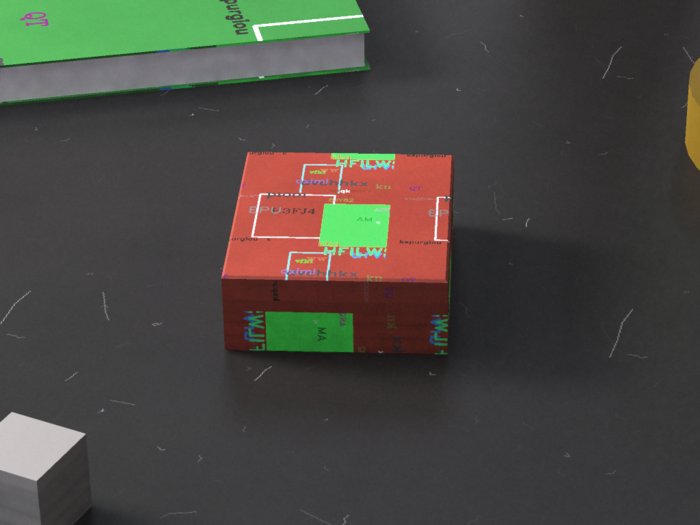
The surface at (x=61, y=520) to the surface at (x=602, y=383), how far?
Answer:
177 mm
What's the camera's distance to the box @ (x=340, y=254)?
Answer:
747 mm
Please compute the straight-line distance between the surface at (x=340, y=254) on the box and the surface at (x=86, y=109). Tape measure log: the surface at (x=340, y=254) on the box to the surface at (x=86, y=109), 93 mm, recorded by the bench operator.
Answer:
93 mm
